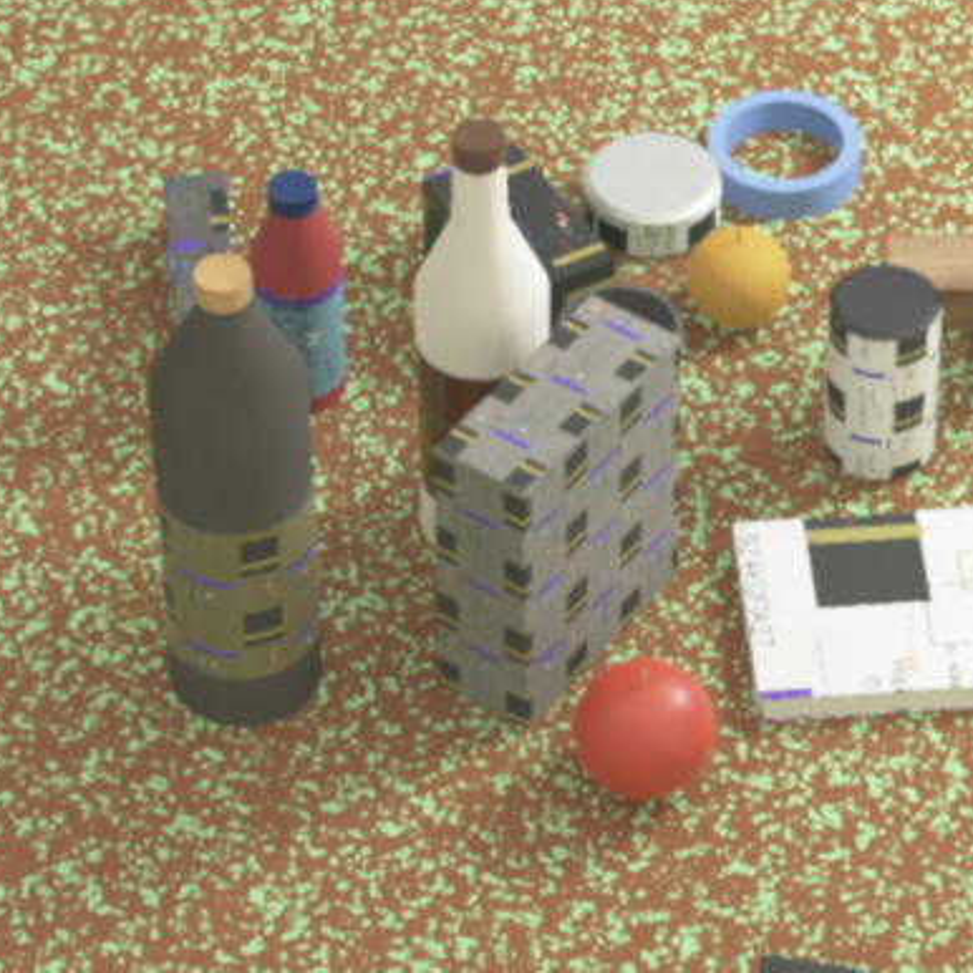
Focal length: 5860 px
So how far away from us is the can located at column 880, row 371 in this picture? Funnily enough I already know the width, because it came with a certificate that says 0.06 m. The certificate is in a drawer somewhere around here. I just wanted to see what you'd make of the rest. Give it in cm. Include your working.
True size = 6.0 cm (as stated)
Opposite edges: (828, 370), (936, 374)
Size in pixels = sqrt((936 - 828)**2 + (374 - 370)**2) = 108 px
Distance = focal length * true size / size in pixels = 5860 * 6.0 / 108 = 325.6 cm
